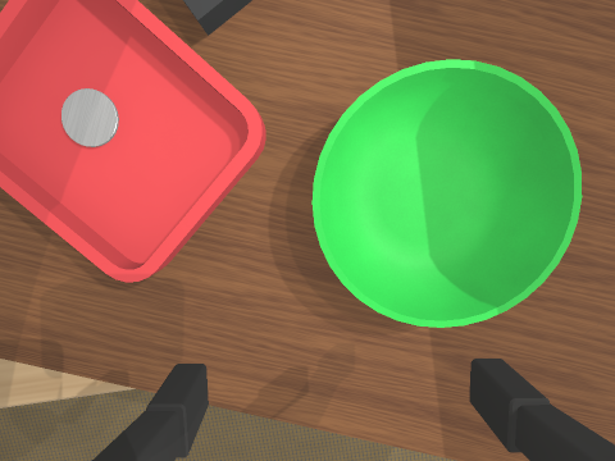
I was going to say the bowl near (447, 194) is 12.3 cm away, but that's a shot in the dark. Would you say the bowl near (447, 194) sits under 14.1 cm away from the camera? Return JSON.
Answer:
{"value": false}
